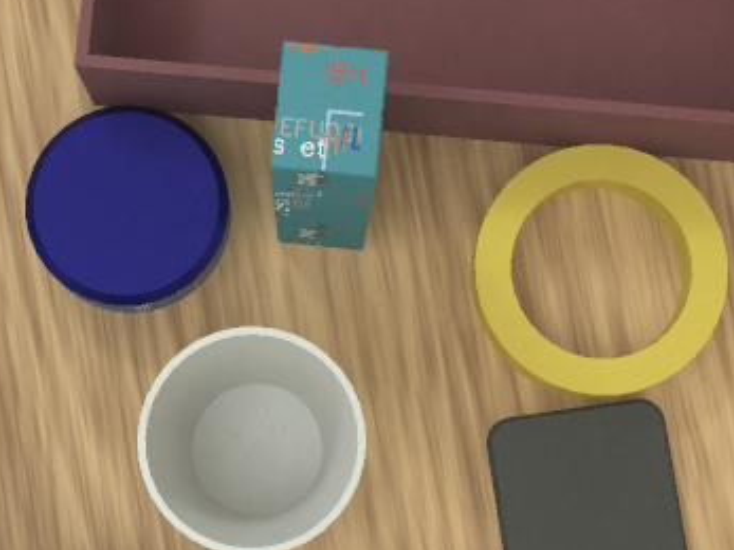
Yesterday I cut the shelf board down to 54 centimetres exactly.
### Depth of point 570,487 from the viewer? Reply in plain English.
Measured from the camera, point 570,487 is 83.6 centimetres away.

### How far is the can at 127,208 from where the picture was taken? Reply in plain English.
The can at 127,208 sits 81.8 centimetres from the camera.

